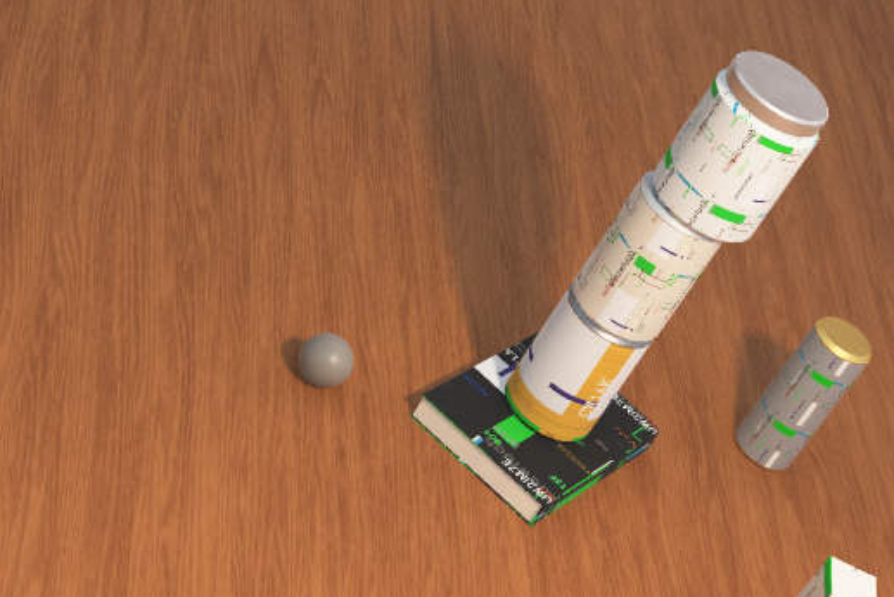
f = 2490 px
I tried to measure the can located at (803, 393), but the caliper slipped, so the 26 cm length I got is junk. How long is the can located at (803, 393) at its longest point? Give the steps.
Distance: about 202.8 cm
Edge pixels: (752, 462), (854, 326)
Apparent size = sqrt((854 - 752)^2 + (462 - 326)^2) = 170 px
True size = distance * apparent size / focal length = 202.8 * 170 / 2490 = 13.8 cm
